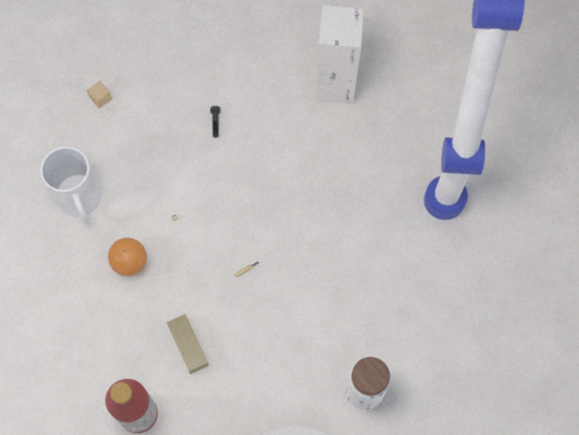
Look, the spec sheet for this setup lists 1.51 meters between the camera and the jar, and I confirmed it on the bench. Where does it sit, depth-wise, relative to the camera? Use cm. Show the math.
Distance from the camera ≈ 151.0 cm, as given
No estimate is needed, so the answer is 151.0 cm.
